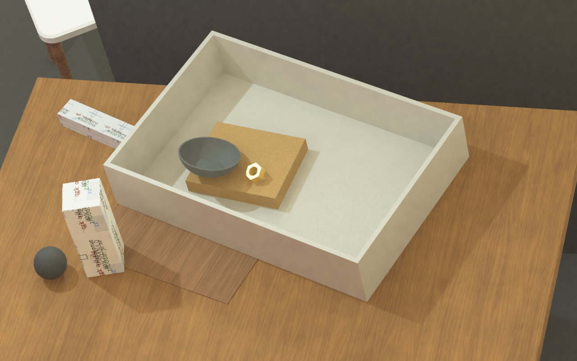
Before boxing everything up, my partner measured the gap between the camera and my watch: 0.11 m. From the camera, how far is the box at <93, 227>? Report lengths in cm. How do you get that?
Physical size ≈ 9.3 cm
Endpoints: (71, 235), (114, 220)
Size in pixels = √((114 - 71)² + (235 - 220)²) = 46 px
Focal length ≈ 2330 px
Distance = focal length × physical size / size in pixels = 2330 × 9.3 / 46 = 471.1 cm
